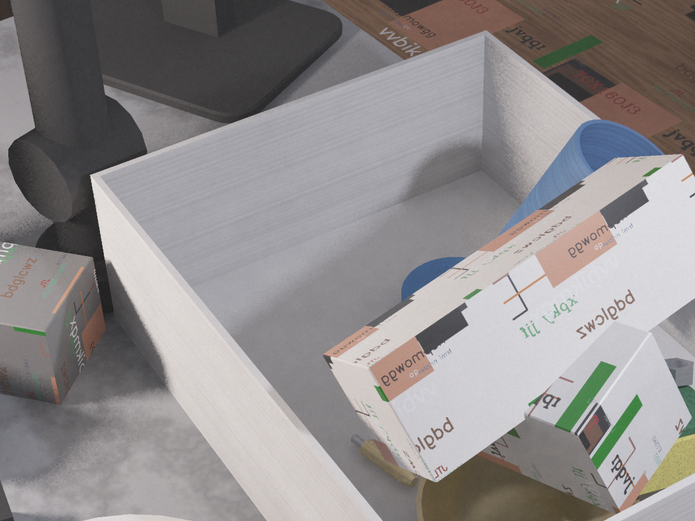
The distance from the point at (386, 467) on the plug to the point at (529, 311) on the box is 18.7 centimeters.
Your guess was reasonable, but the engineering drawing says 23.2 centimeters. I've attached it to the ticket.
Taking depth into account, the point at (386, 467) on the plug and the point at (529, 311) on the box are 23.2 centimeters apart.
